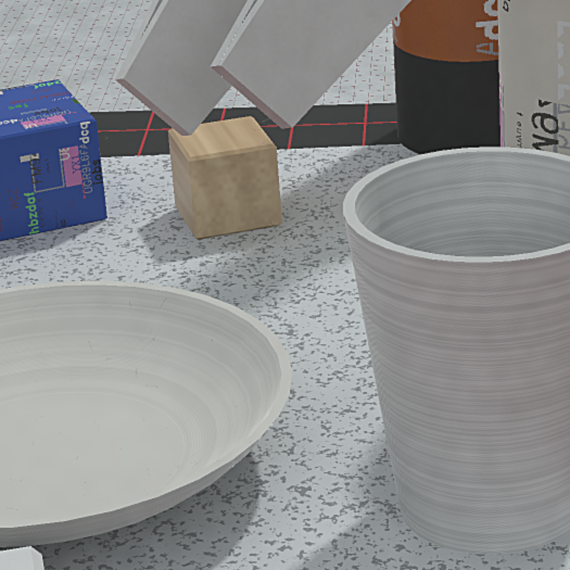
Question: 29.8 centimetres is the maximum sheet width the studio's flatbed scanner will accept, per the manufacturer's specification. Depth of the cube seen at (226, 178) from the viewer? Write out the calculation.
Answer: True size ≈ 3.7 cm
Opposite edges: (174, 185), (277, 169)
Size in pixels = √((277 - 174)² + (185 - 169)²) = 104 px
Focal length ≈ 2030 px
Distance from the camera = focal length · true size / size in pixels = 2030 · 3.7 / 104 = 72.2 cm
